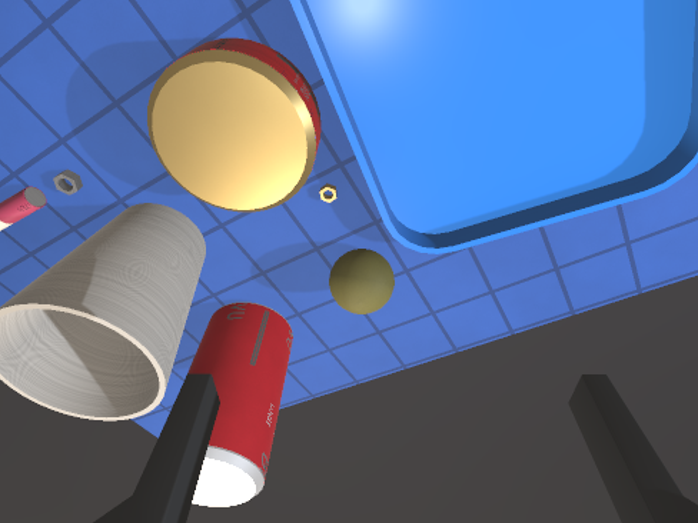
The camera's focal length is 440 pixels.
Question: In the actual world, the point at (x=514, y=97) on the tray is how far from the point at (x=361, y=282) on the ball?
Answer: around 13.2 cm

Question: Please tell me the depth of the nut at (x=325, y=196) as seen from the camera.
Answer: around 27.4 cm

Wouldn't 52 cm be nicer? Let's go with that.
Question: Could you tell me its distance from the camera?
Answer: around 27.4 cm

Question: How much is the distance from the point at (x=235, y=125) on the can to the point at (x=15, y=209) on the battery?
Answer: around 16.8 cm

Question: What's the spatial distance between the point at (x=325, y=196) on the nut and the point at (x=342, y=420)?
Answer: around 145.7 cm

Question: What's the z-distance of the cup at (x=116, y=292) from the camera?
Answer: around 21.1 cm

